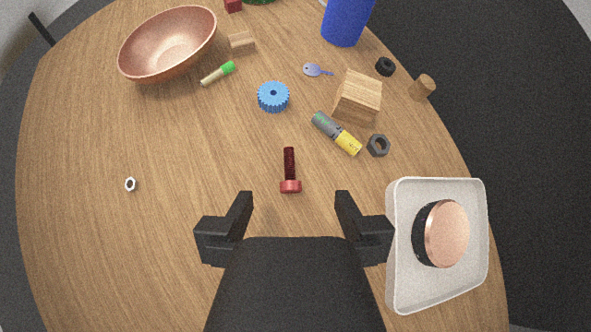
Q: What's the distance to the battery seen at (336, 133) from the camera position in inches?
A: 9.1 inches.
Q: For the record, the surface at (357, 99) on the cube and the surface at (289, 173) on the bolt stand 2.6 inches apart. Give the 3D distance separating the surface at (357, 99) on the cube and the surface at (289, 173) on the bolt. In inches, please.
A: 2.6 inches.
